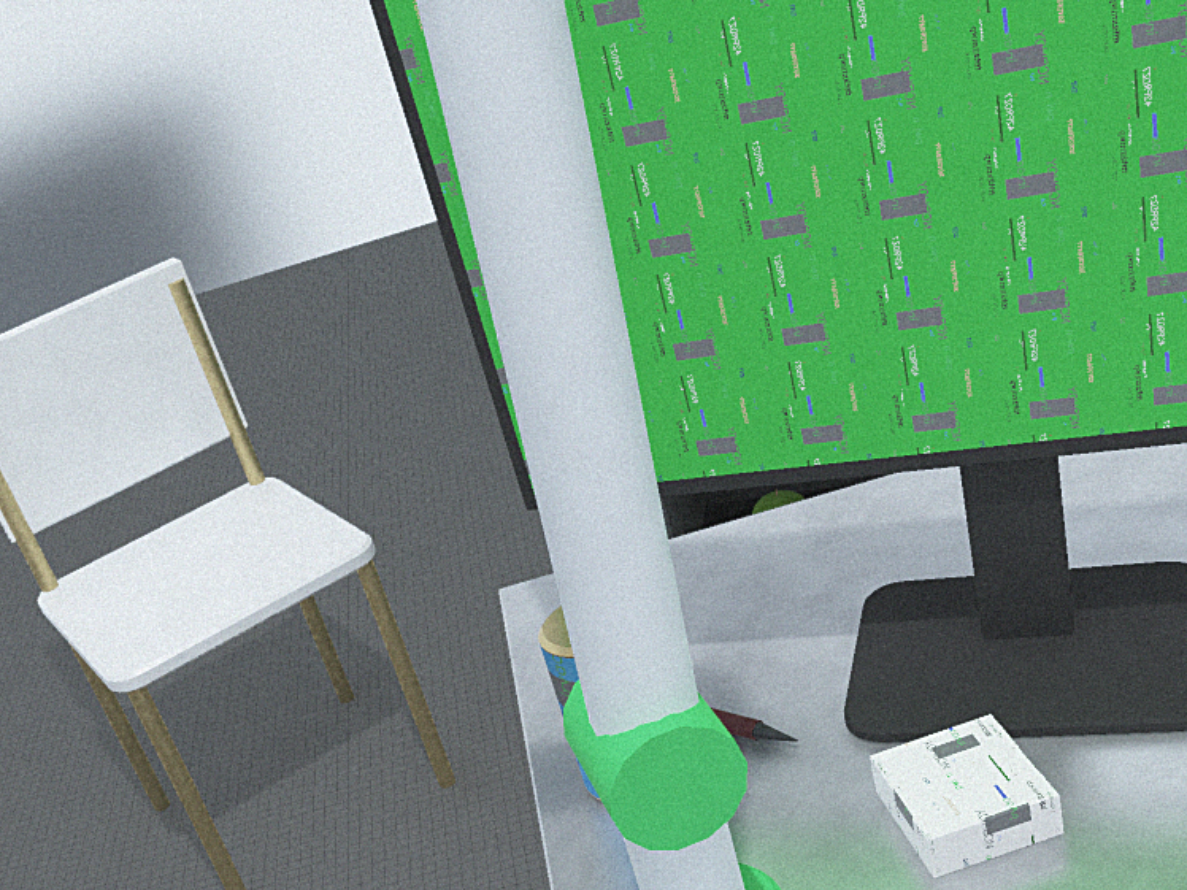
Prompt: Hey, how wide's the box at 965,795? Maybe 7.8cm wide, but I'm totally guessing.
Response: Around 8.2cm across.

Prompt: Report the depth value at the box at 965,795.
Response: 83.9cm, roughly.

